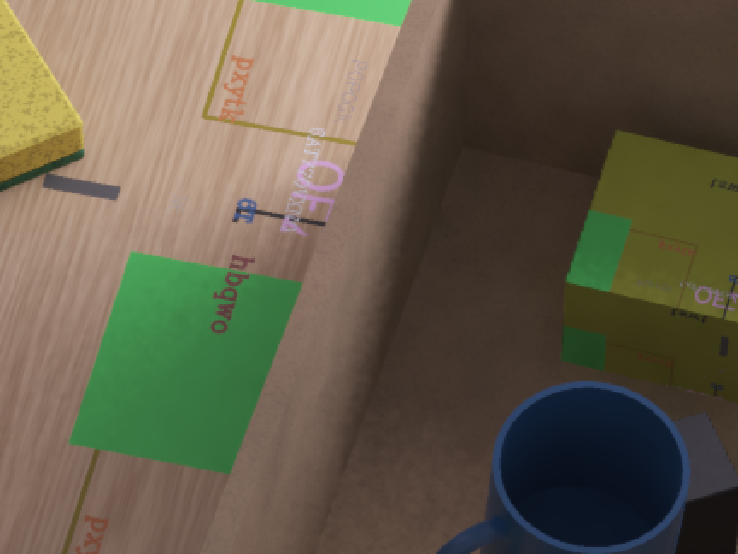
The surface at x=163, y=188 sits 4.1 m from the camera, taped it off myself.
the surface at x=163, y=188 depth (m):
4.1
